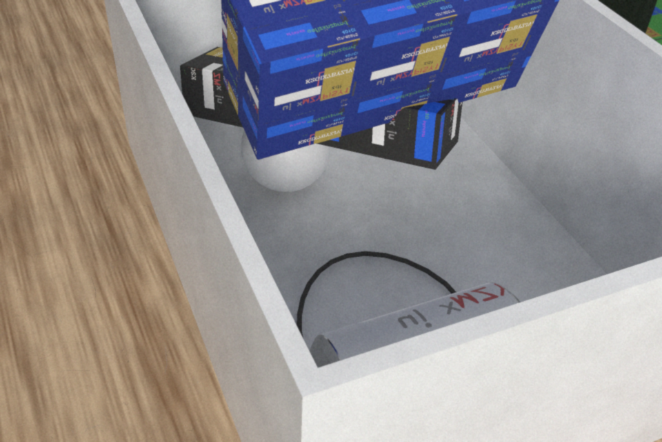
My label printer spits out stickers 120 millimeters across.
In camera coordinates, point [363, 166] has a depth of 634 millimeters.
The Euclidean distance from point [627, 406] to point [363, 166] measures 304 millimeters.
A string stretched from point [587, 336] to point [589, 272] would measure 240 millimeters.
